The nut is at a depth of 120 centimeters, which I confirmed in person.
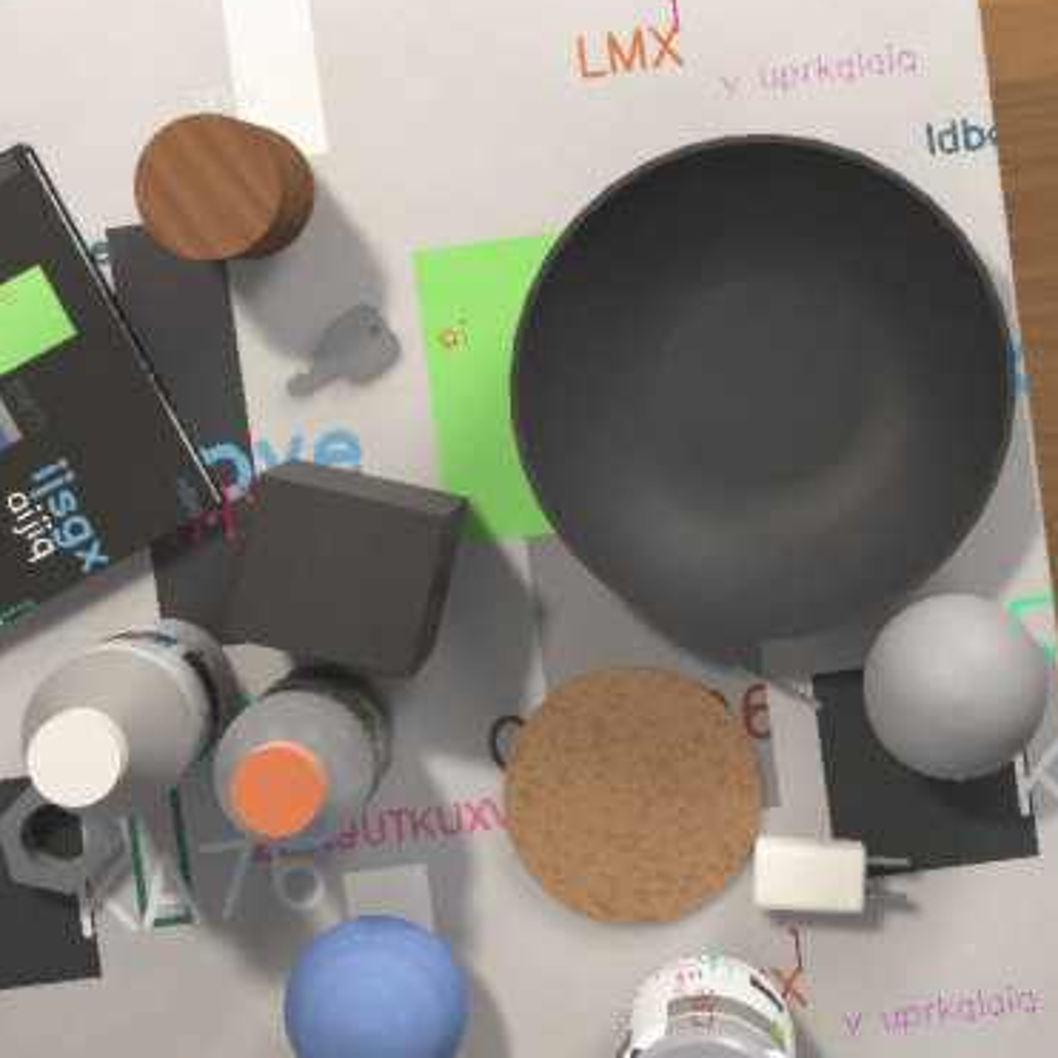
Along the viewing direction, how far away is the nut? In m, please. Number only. 1.2
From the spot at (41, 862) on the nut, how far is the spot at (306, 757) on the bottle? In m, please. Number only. 0.173
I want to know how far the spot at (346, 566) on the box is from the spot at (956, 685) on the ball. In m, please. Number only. 0.225
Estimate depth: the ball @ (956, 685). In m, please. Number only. 1.141
